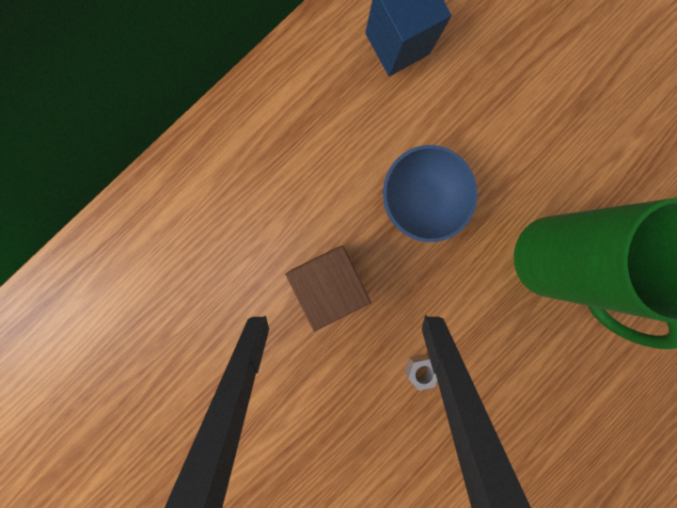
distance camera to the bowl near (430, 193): 259 millimeters
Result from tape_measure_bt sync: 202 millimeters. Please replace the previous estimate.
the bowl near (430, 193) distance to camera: 202 millimeters
